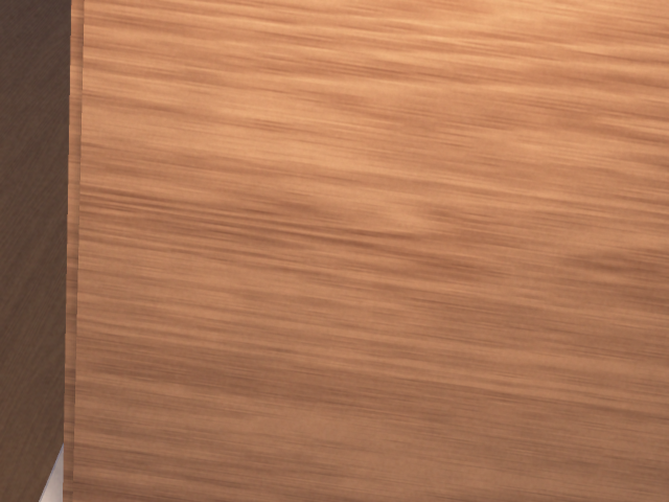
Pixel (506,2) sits 57 centimetres from the camera.
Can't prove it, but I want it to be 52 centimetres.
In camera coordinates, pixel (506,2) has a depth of 57 centimetres.
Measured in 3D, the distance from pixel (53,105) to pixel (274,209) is 248 centimetres.
